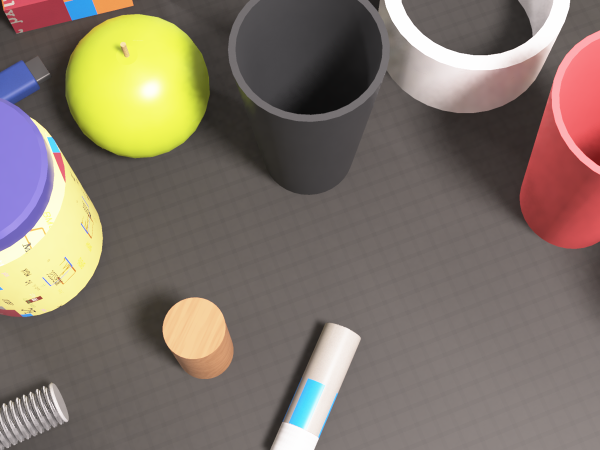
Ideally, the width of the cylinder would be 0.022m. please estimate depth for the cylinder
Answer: 0.425m
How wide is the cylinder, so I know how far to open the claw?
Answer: 0.026m
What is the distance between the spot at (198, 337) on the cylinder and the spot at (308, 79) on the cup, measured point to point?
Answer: 0.139m
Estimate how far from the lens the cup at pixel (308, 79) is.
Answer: 0.479m
